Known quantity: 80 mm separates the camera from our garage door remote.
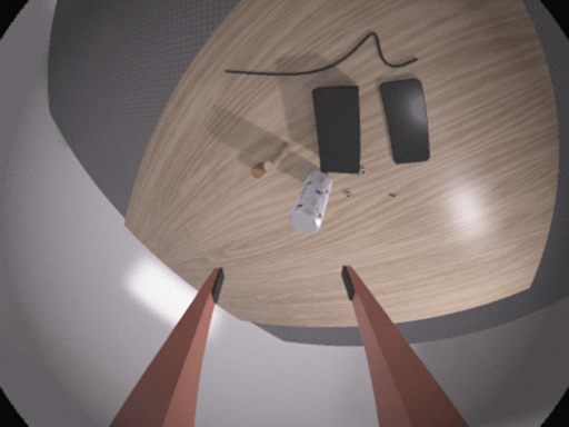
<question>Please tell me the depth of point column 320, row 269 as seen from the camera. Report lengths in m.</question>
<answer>approximately 0.64 m</answer>
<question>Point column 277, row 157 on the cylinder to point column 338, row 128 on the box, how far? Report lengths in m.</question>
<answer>approximately 0.115 m</answer>
